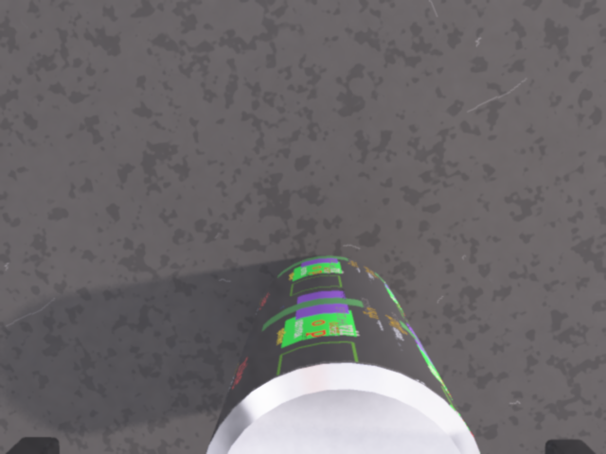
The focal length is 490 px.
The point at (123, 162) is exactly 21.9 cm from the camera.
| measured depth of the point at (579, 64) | 20.9 cm |
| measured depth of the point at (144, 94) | 21.4 cm |
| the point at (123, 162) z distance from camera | 21.9 cm |
